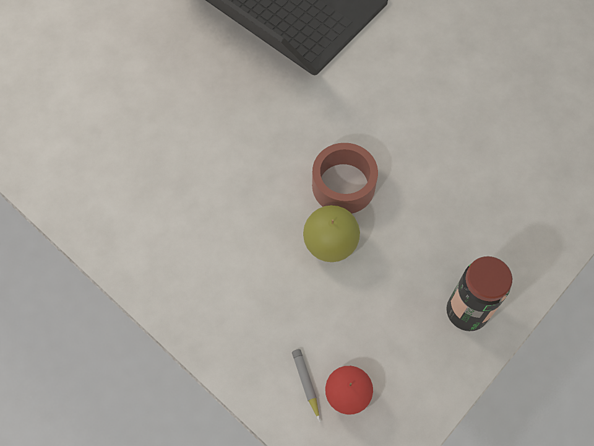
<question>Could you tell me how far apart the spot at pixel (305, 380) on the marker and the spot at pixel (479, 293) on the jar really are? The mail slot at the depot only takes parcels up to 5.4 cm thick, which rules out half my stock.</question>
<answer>I get 27 cm.</answer>
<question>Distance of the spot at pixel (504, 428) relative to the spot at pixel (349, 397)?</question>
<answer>approx 94.8 cm</answer>
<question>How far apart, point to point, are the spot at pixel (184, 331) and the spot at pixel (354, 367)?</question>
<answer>Roughly 25.3 cm in a straight line.</answer>
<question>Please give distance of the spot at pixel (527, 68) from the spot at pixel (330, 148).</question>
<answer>Close to 38.5 cm.</answer>
